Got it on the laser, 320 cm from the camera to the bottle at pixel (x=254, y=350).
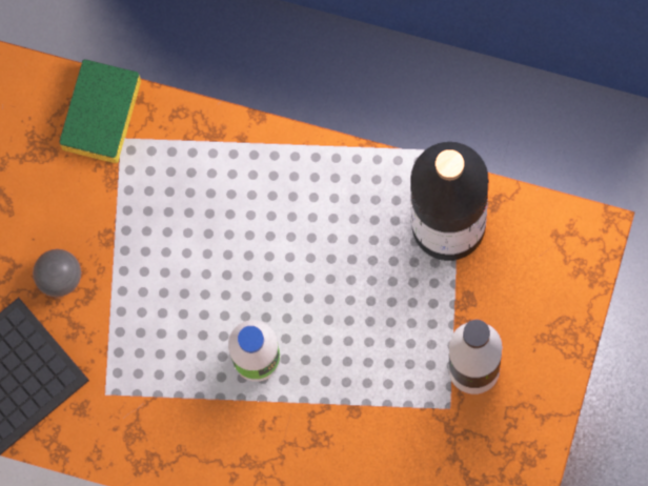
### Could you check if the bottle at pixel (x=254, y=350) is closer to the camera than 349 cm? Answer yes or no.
Yes.

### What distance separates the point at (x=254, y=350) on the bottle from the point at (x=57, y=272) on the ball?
Approx. 22 cm.

